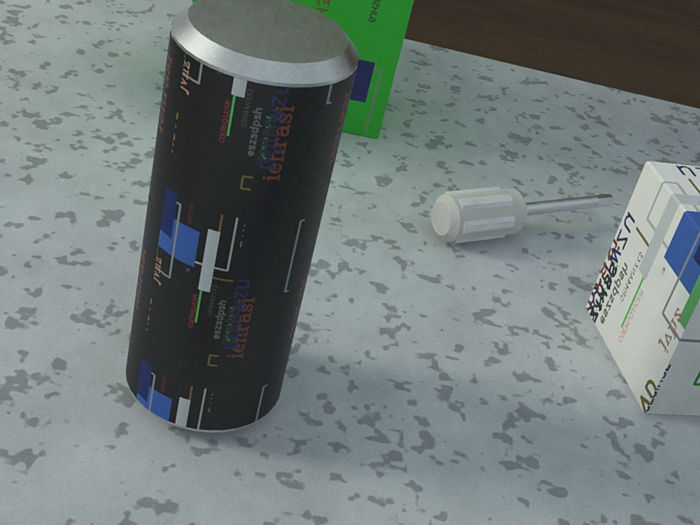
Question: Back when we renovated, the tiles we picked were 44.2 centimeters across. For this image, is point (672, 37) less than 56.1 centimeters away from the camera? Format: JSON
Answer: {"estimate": false}

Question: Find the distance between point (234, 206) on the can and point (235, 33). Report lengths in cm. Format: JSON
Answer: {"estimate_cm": 4.7}

